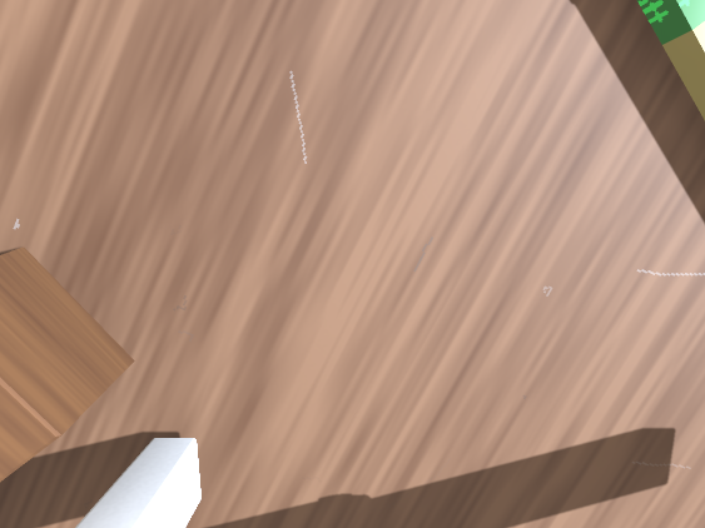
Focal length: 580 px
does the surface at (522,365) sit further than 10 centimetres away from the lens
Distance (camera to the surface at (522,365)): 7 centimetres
no
